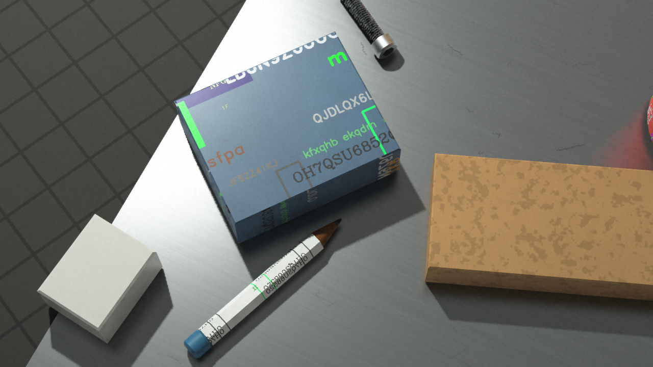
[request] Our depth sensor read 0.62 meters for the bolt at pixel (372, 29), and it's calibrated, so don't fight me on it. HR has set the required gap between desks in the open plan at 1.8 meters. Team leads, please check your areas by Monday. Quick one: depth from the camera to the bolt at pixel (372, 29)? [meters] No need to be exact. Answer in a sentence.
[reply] The camera is separated from the bolt at pixel (372, 29) by 0.62 meters.
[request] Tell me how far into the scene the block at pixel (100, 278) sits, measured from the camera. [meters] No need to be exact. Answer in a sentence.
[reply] The z-distance from the camera to the block at pixel (100, 278) is 0.56 meters.
